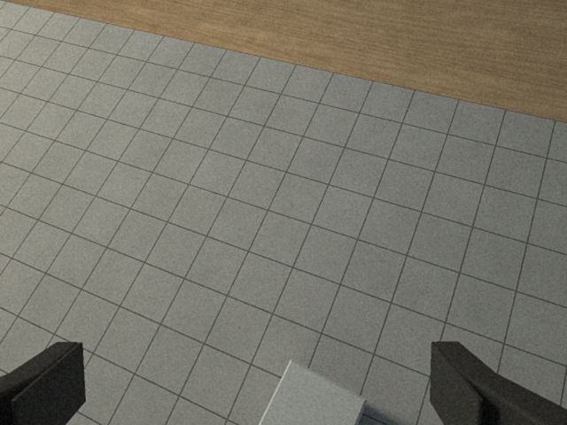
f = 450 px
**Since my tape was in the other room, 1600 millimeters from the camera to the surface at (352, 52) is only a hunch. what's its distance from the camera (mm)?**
1329

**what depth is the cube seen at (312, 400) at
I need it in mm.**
298

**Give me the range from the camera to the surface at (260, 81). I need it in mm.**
503

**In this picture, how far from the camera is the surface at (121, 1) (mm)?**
1590

